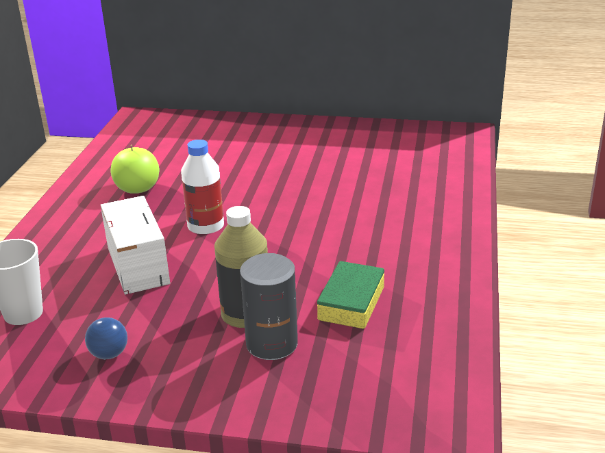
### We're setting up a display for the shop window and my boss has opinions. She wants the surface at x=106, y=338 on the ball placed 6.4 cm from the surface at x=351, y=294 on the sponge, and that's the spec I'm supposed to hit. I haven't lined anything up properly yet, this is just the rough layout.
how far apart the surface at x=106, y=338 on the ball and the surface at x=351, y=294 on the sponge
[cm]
31.8 cm

